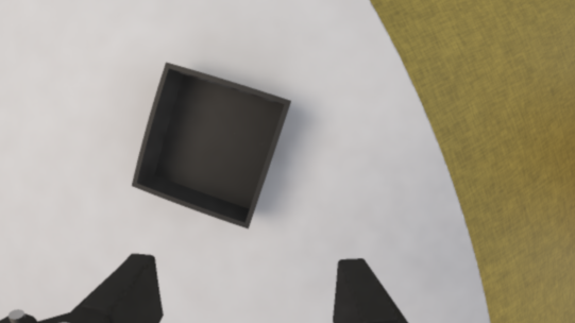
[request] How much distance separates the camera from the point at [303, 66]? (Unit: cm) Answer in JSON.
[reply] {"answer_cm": 25}
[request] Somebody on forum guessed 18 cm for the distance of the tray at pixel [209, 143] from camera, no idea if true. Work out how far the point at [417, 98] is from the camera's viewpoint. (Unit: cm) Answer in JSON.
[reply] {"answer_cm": 26}
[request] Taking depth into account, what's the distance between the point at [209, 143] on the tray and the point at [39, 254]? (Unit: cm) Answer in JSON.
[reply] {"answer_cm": 23}
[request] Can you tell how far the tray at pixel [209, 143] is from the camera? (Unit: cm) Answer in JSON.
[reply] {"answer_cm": 26}
